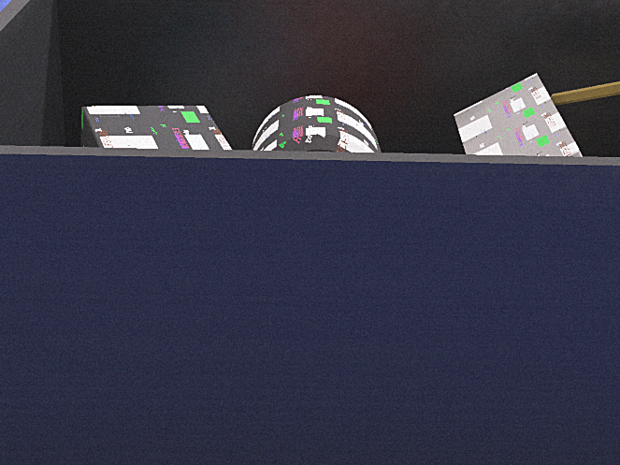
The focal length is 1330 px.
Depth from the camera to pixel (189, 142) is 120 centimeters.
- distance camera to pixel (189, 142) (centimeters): 120
